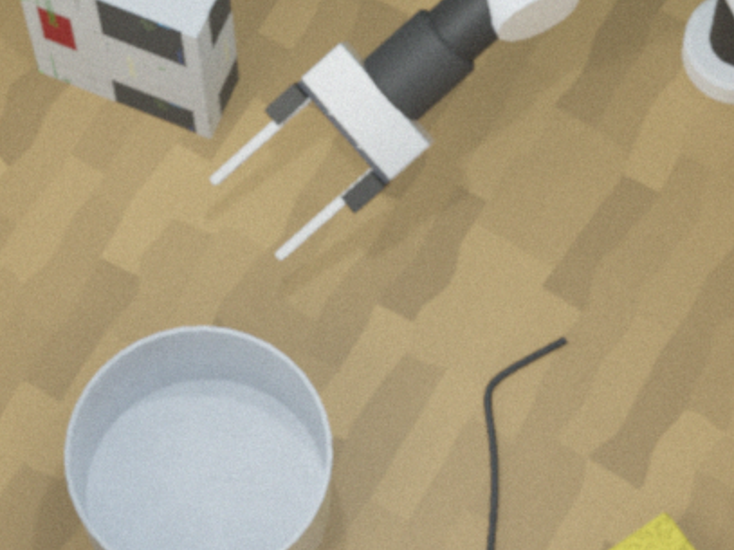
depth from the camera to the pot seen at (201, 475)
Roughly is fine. 259 cm
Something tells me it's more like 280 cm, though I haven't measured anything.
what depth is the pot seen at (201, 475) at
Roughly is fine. 259 cm
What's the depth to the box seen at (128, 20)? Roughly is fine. 253 cm
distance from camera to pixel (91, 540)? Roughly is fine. 252 cm
